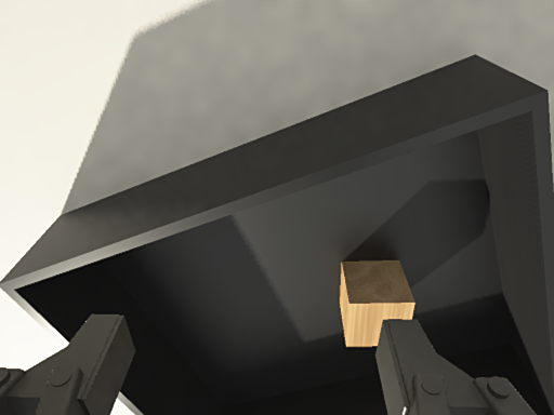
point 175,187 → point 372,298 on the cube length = 10.5 centimetres
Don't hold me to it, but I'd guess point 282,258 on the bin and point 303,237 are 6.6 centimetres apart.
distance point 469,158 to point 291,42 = 9.5 centimetres
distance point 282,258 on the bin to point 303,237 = 1.8 centimetres
